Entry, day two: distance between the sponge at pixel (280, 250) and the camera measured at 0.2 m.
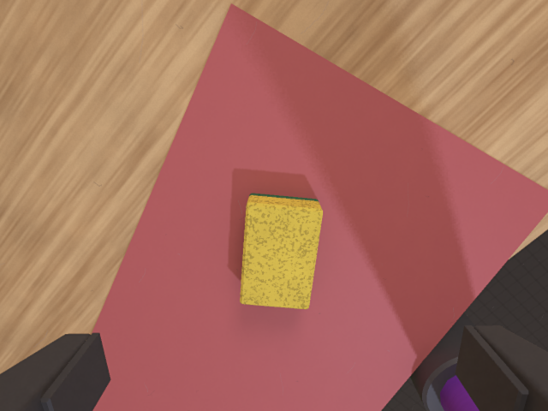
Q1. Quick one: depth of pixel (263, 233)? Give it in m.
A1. 0.2 m

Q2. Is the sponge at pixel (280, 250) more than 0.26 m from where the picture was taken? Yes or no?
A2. No

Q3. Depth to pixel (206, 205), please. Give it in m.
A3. 0.22 m

